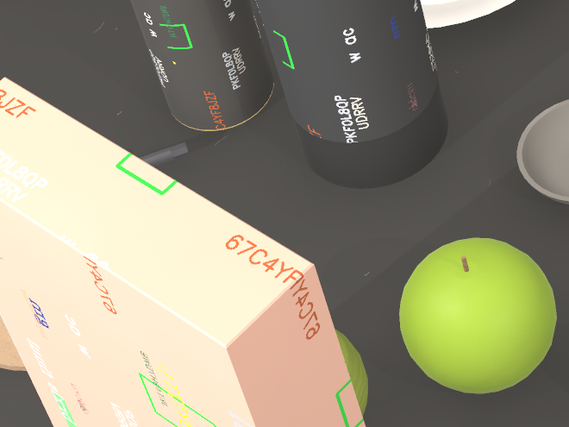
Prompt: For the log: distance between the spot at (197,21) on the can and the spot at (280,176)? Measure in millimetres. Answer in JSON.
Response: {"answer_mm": 106}

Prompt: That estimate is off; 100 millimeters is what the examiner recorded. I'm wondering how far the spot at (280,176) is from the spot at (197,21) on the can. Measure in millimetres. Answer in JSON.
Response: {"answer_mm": 100}

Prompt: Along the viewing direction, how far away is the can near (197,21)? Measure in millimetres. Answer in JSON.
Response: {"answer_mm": 1310}

